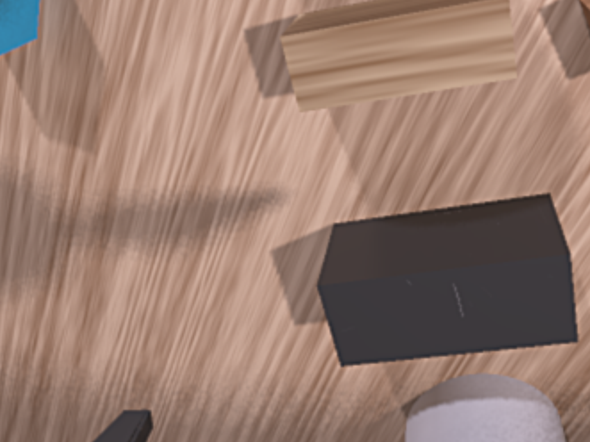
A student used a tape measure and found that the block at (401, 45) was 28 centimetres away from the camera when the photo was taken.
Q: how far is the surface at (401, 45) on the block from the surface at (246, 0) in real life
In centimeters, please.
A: 9.5 centimetres
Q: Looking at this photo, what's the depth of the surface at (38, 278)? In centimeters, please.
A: 45.2 centimetres
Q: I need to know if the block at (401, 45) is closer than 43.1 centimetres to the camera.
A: yep
